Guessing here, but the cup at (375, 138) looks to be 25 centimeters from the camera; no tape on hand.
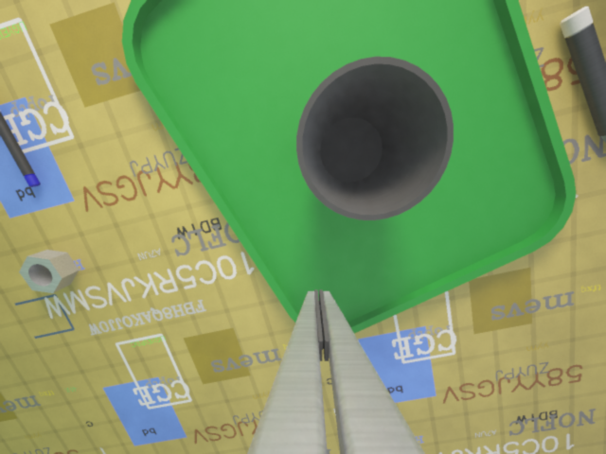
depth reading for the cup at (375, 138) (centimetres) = 19.1
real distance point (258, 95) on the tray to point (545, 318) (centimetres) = 31.7
